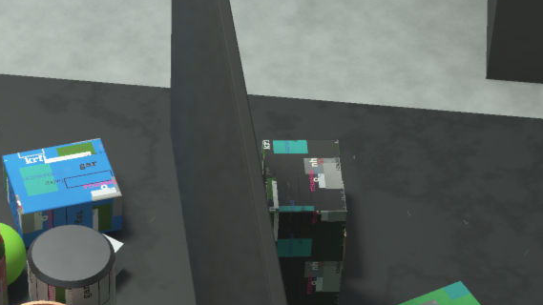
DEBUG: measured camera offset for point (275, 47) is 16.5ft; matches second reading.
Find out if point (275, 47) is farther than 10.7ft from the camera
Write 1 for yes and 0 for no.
1
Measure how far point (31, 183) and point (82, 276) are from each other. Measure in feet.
0.9ft
